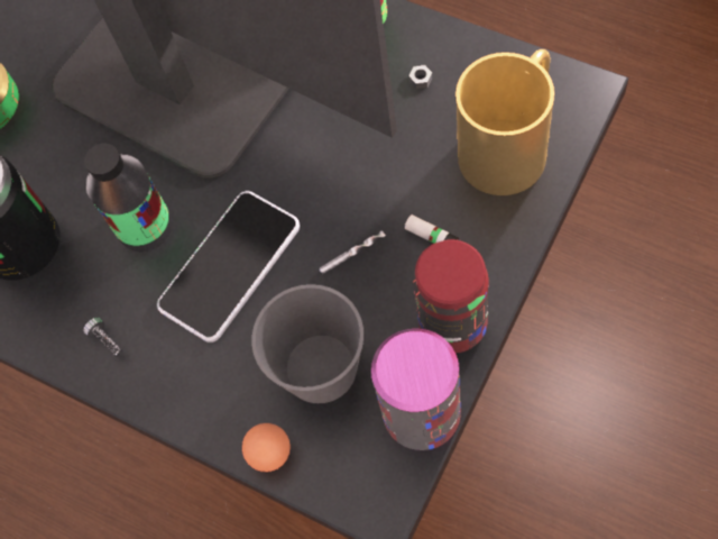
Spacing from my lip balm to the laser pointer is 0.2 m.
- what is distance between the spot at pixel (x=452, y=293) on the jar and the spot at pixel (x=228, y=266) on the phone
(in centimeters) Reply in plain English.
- Straight-line distance, the spot at pixel (x=452, y=293) on the jar to the spot at pixel (x=228, y=266) on the phone: 24.4 cm.
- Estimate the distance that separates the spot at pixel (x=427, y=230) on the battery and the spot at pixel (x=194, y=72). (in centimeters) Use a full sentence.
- Taking depth into account, the spot at pixel (x=427, y=230) on the battery and the spot at pixel (x=194, y=72) are 29.8 cm apart.
